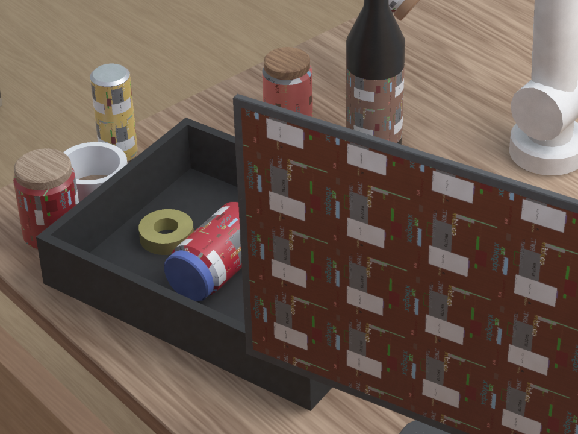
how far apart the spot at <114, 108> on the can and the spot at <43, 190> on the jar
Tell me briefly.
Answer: Estimated: 0.2 m.
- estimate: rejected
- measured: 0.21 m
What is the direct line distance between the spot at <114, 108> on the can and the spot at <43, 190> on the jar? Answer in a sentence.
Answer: No need to estimate: it's 0.21 m.
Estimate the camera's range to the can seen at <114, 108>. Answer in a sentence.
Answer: It's 2.18 m away.
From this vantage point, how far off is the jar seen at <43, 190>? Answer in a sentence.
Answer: It's 2.03 m away.
